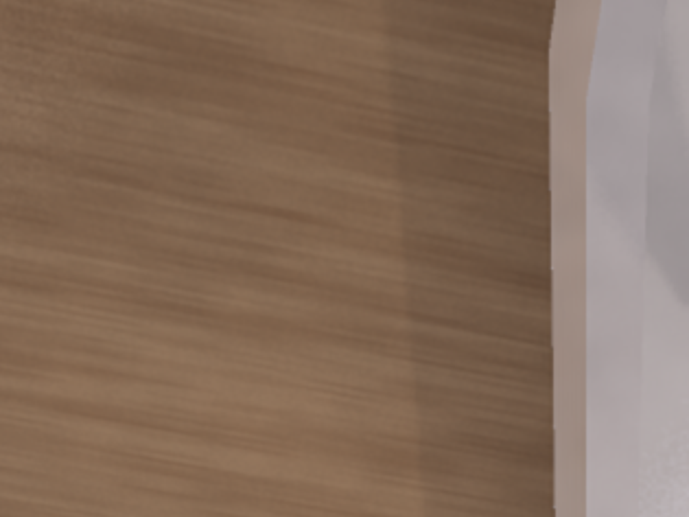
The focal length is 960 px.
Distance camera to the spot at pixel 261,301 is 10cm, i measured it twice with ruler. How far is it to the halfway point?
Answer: 5cm
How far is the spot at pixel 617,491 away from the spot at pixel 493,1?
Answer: 4.5cm
